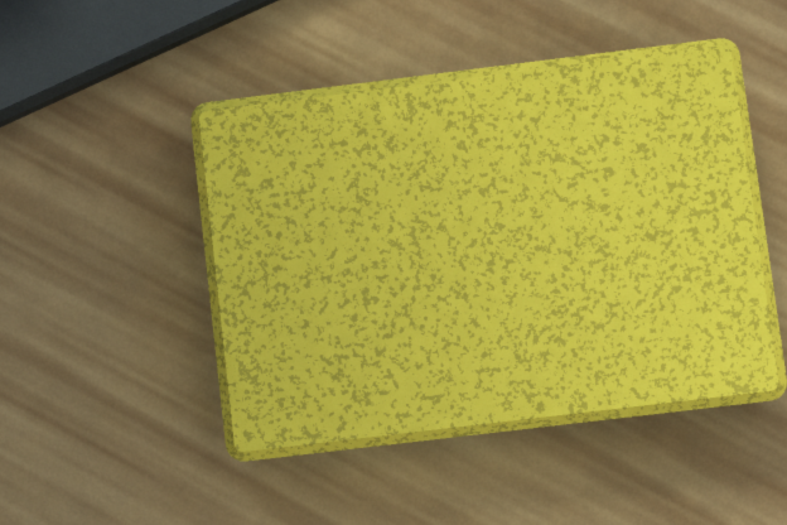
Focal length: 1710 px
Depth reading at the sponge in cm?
33.5 centimetres.
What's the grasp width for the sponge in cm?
7.1 centimetres.
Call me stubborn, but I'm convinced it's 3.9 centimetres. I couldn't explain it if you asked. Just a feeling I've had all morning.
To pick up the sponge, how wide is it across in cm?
7.1 centimetres.
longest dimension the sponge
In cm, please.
10.9 centimetres.
